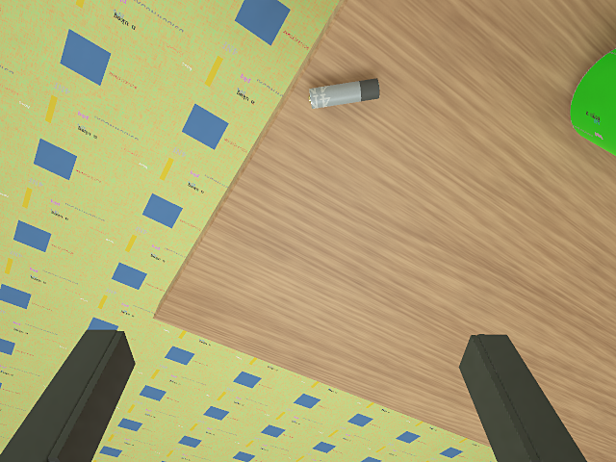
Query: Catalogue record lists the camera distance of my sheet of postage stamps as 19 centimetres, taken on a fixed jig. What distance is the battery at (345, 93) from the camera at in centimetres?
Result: 26.9 centimetres
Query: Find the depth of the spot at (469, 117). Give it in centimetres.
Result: 29.5 centimetres
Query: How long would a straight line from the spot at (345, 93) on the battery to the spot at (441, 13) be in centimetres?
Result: 8.2 centimetres
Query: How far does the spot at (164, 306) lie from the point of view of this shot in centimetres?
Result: 40.6 centimetres
